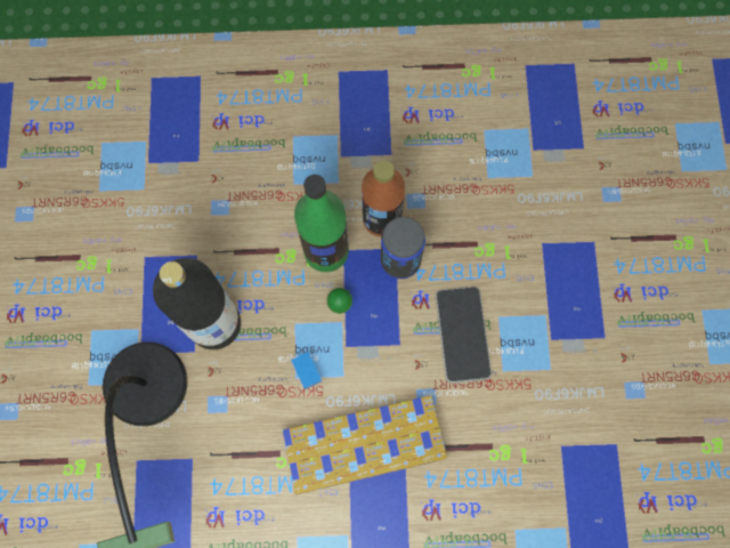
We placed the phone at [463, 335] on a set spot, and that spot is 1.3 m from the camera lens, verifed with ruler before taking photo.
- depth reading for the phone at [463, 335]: 1.3 m.
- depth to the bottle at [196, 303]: 1.078 m.
